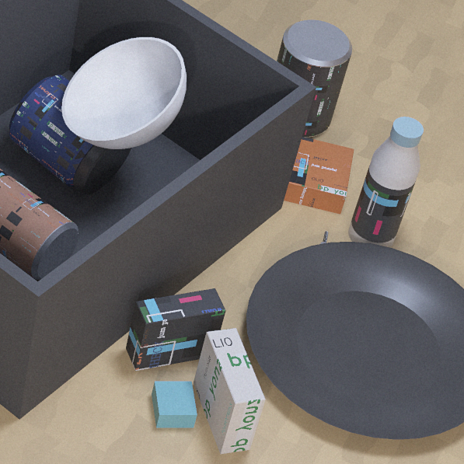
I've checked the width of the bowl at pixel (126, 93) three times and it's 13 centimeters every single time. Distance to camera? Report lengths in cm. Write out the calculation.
Actual size ≈ 13.0 cm (as stated)
Edges: (82, 138), (174, 46)
Apparent size = sqrt((174 - 82)^2 + (138 - 46)^2) = 130 px
Focal length ≈ 1800 px
Depth = focal length * actual size / apparent size = 1800 * 13.0 / 130 = 180.0 cm
